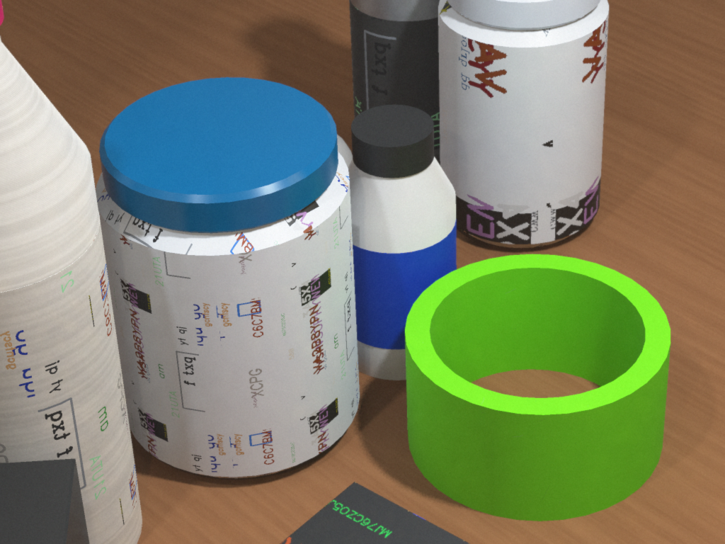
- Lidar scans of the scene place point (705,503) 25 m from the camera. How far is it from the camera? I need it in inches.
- It looks closer to 25.3 inches, so I'd double-check that 25 m.
